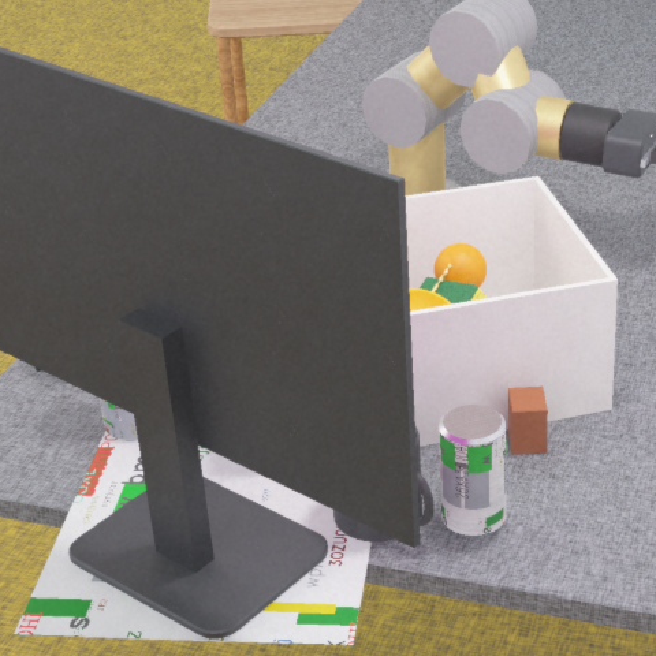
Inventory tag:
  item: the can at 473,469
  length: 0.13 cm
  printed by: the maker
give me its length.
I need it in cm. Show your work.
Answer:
0.13 cm can't be right, so I'll go by the picture.
Distance from the camera ≈ 150.6 cm
Edge pixels: (472, 405), (472, 536)
Span in pixels = 536 − 405 = 131 px
Focal length ≈ 1510 px
Physical span = distance from the camera × span in pixels / focal length = 150.6 × 131 / 1510 = 13.1 cm
